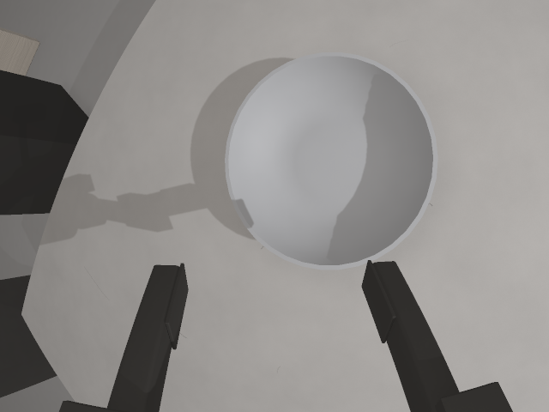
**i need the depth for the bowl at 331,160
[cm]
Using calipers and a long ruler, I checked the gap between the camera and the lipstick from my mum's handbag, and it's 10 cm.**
About 24 cm.

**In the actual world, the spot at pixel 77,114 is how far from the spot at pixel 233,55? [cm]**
About 124 cm.

